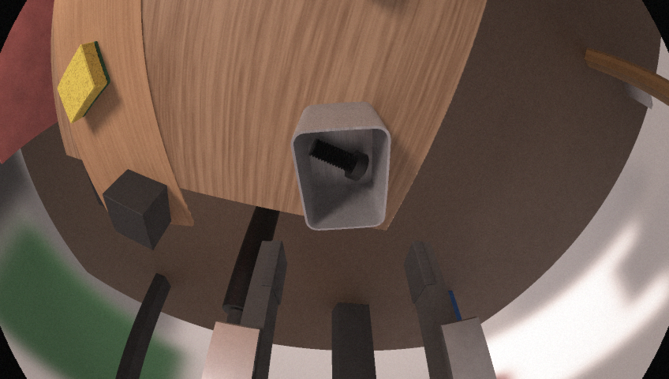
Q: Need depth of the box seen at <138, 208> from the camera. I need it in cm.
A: 21.2 centimetres
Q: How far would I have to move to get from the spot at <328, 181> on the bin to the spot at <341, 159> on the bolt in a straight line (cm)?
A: 4.9 centimetres
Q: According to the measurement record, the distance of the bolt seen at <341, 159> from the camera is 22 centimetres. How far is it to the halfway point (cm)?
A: 11 centimetres
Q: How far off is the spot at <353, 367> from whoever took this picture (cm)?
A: 166.5 centimetres
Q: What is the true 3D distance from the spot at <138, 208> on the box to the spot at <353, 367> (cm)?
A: 225.5 centimetres
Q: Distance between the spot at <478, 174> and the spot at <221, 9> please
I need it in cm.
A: 158 centimetres
